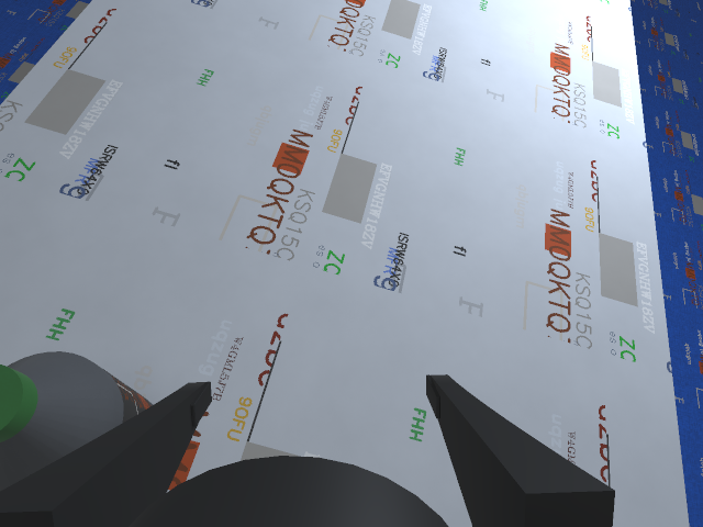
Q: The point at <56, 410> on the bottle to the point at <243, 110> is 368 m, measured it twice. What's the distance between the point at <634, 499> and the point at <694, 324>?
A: 1182 mm
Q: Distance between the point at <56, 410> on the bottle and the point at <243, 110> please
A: Roughly 368 mm. The 368 m figure must have the wrong number or unit.
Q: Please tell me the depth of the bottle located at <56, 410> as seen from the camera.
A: 198 mm
